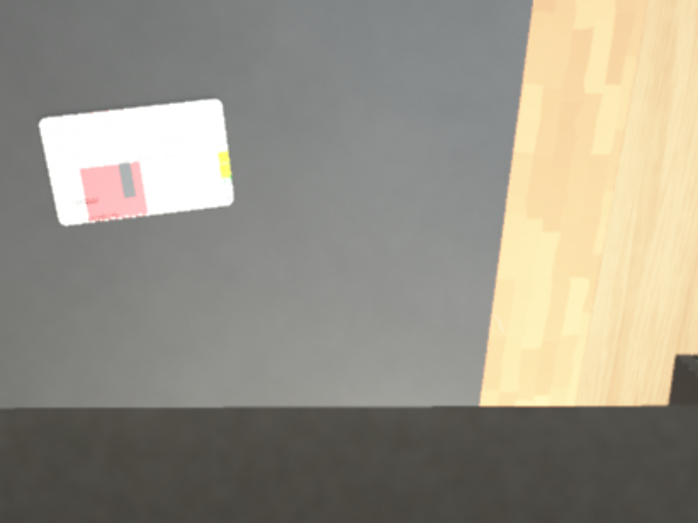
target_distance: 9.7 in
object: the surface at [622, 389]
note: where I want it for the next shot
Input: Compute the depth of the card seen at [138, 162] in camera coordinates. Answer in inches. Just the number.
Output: 15.1
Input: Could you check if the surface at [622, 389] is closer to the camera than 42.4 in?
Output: No
